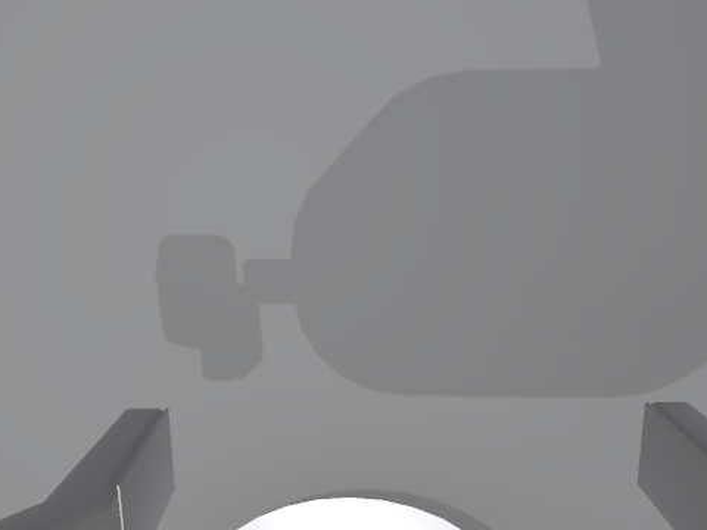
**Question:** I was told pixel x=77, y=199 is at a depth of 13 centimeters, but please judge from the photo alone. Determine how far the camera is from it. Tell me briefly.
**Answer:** Pixel x=77, y=199 is at a depth of 13.7 centimeters.

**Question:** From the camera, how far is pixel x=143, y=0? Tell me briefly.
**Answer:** The range from the camera to pixel x=143, y=0 is 12.4 centimeters.

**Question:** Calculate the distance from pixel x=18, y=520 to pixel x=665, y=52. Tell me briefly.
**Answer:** Straight-line distance, pixel x=18, y=520 to pixel x=665, y=52: 13.7 centimeters.

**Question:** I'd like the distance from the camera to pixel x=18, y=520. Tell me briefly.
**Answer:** Measured from the camera, pixel x=18, y=520 is 8.2 centimeters away.

